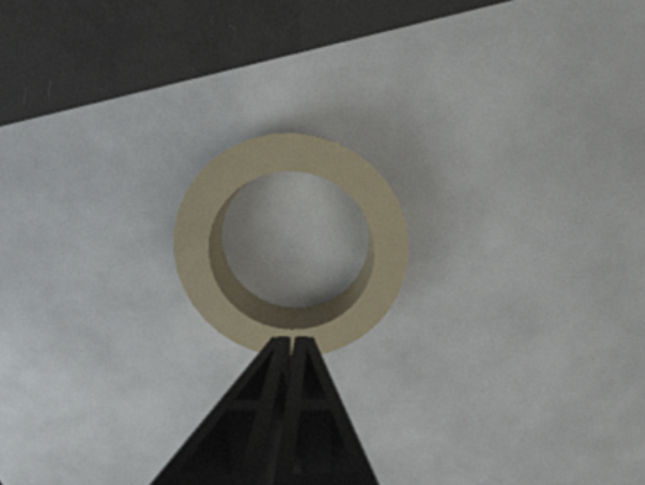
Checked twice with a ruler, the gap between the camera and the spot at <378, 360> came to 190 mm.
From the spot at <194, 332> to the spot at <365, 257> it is 93 mm.
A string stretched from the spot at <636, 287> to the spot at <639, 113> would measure 82 mm.
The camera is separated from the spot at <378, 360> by 190 mm.
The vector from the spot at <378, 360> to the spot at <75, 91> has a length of 184 mm.
